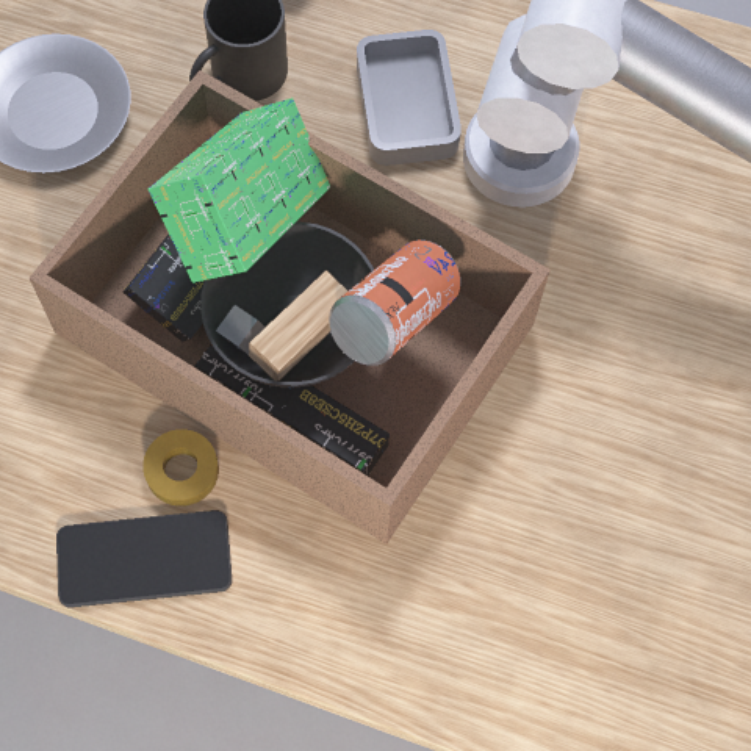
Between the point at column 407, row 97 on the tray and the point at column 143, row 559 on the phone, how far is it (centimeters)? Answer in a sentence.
Going straight from the point at column 143, row 559 on the phone to the point at column 407, row 97 on the tray covers 55 cm.
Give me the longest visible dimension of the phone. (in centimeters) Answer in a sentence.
The overall length of the phone works out to 15 cm.
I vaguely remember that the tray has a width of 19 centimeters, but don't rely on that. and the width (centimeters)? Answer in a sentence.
In reality, the tray is 10 cm wide.
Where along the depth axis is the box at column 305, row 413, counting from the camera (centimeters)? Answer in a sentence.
Relative to the camera, the box at column 305, row 413 sits at a depth of 128 cm.
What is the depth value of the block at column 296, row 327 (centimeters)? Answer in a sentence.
Along the camera's viewing axis, the block at column 296, row 327 is 123 cm out.
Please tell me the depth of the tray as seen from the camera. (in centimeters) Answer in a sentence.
In camera coordinates, the tray has a depth of 144 cm.
